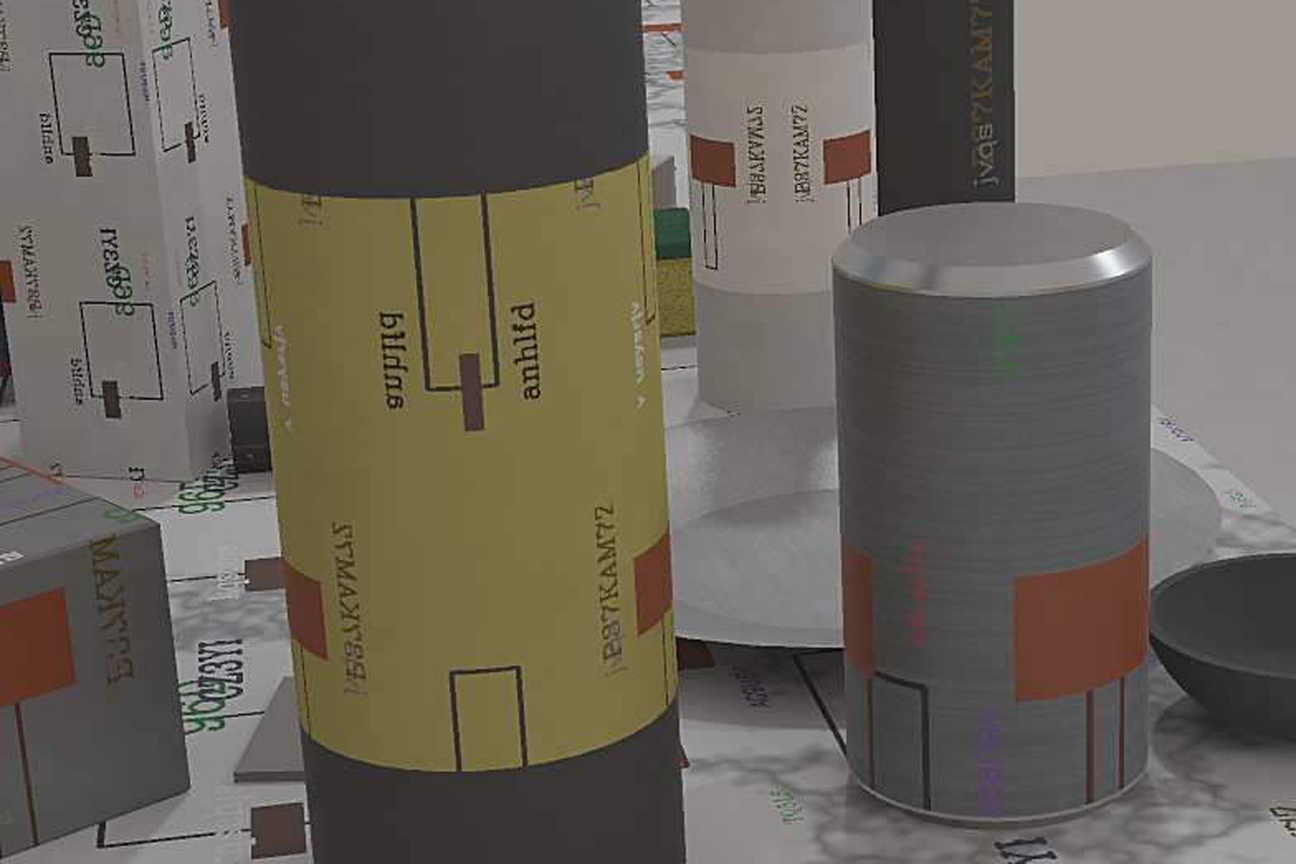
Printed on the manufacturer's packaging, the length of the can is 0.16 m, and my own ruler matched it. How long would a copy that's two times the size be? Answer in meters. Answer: 0.32
